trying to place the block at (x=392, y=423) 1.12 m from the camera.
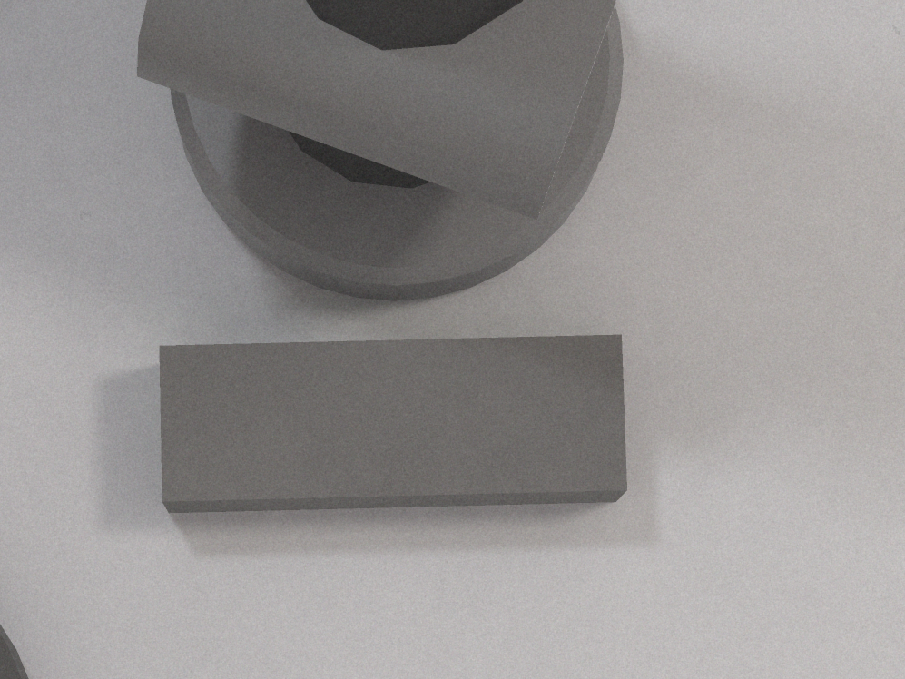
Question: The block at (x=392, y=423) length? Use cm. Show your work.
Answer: Distance ≈ 84.9 cm
Opposite edges: (161, 429), (624, 418)
Size in pixels = √((624 - 161)² + (429 - 418)²) = 463 px
Focal length ≈ 3190 px
Physical size = distance × size in pixels / focal length = 84.9 × 463 / 3190 = 12.3 cm
